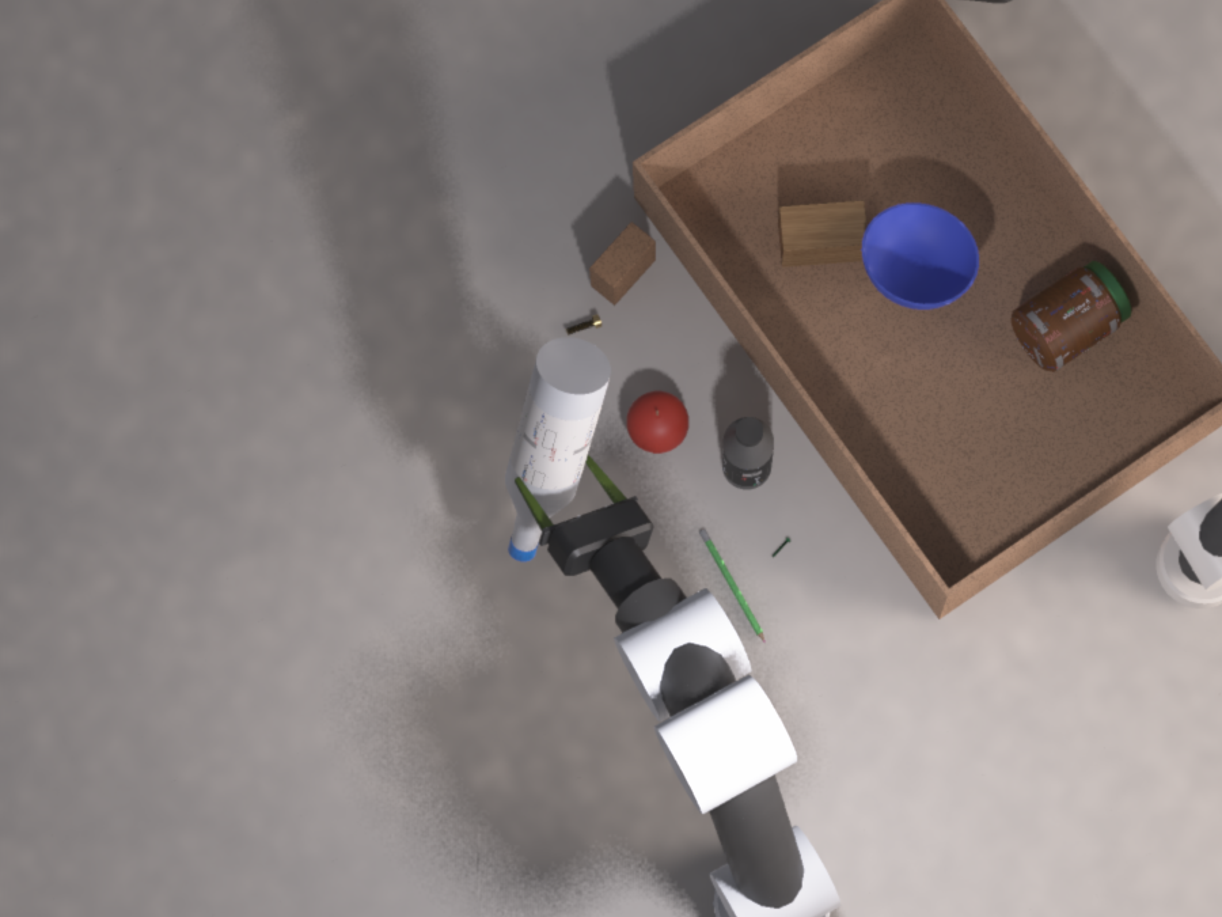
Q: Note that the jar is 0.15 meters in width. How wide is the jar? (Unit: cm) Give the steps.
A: Real size ≈ 15.0 cm (your figure)
Answer: 15.0 cm
